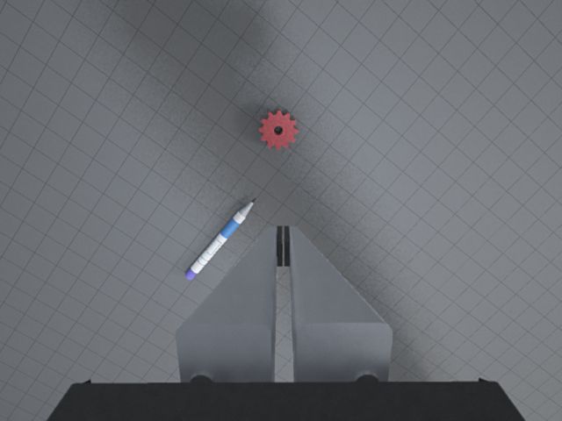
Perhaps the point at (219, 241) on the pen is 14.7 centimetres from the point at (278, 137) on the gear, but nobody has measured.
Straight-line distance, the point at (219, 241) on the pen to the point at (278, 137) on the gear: 13.6 centimetres.
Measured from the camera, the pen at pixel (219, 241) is 42.9 centimetres away.
